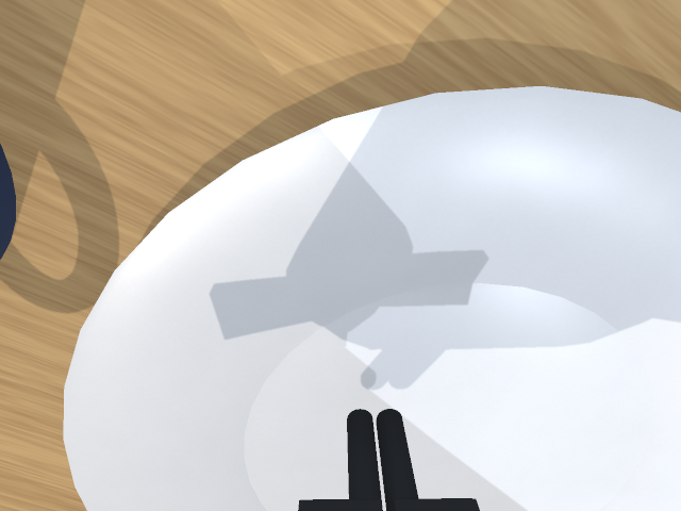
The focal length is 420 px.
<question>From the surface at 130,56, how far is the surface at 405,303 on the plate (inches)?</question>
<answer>3.7 inches</answer>
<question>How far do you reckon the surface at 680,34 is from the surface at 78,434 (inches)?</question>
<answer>7.5 inches</answer>
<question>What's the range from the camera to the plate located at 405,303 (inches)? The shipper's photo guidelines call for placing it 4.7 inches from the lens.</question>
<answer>4.8 inches</answer>
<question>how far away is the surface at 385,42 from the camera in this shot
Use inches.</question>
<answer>3.8 inches</answer>
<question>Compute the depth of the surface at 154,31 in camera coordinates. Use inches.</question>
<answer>3.7 inches</answer>
